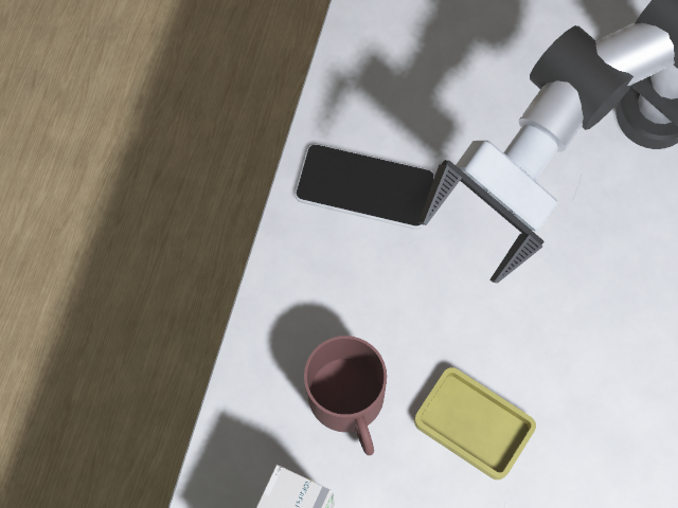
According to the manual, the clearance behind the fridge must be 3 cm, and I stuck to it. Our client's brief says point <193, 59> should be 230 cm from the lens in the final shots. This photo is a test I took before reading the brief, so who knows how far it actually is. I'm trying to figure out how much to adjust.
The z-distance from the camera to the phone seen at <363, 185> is 131.3 cm.
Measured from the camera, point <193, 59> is 205.5 cm away.
